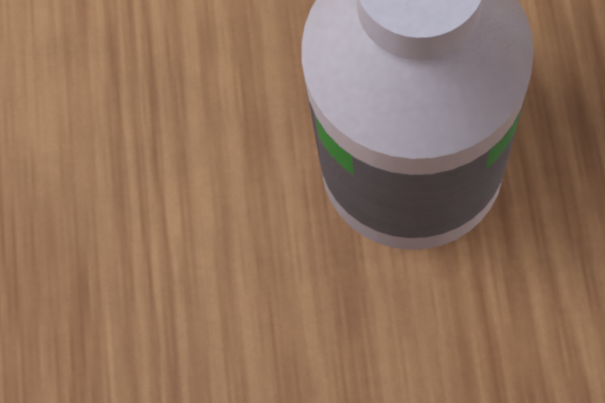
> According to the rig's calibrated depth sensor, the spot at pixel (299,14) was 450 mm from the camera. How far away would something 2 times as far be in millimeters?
900 mm
